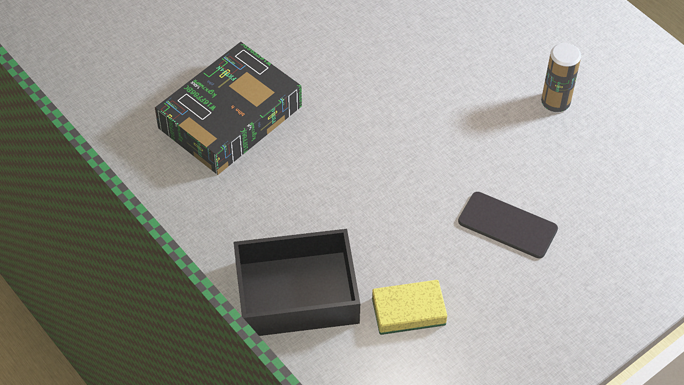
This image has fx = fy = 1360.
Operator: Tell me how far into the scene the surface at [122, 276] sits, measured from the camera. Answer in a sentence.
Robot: The camera sees the surface at [122, 276] at a depth of 2.15 metres.
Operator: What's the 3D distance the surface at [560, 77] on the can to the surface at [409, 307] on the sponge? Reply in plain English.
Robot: Straight-line distance, the surface at [560, 77] on the can to the surface at [409, 307] on the sponge: 0.51 metres.
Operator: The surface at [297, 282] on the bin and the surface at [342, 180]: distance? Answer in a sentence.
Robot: Taking depth into account, the surface at [297, 282] on the bin and the surface at [342, 180] are 0.22 metres apart.
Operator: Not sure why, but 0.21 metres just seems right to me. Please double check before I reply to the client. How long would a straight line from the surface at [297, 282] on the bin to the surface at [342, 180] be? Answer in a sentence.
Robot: The vector from the surface at [297, 282] on the bin to the surface at [342, 180] has a length of 0.22 metres.
